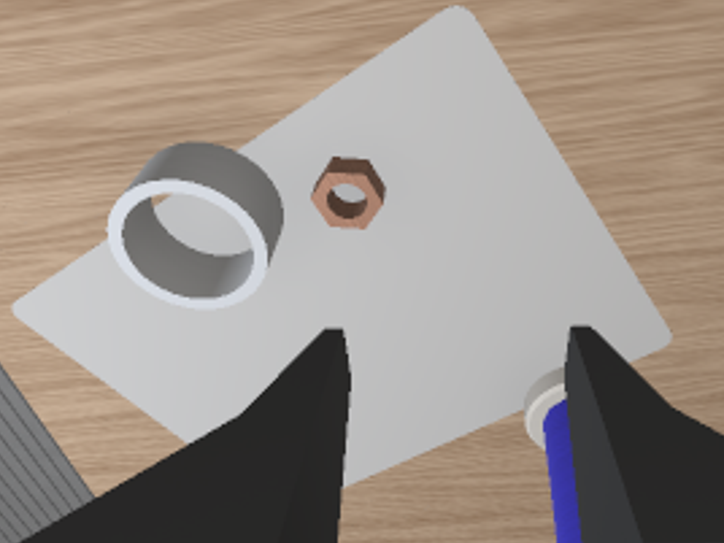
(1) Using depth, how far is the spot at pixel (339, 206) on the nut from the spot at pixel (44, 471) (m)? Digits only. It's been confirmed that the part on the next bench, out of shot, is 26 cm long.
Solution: 1.704
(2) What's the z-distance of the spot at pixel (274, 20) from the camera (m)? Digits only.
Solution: 0.394
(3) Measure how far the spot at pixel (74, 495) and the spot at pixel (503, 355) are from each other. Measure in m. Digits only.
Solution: 1.714
